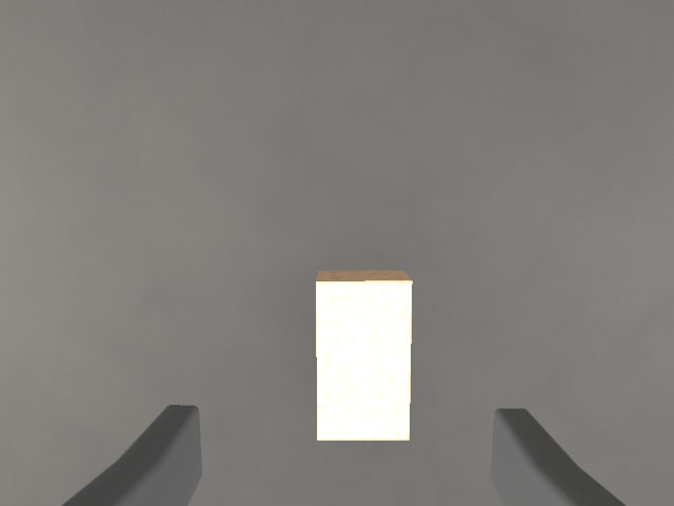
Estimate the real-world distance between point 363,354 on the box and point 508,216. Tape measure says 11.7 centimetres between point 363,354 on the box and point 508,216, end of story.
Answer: 11.7 centimetres
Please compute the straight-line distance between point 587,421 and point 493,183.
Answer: about 16 centimetres
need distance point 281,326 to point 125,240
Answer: about 10.5 centimetres
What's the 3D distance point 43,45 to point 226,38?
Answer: about 10.3 centimetres
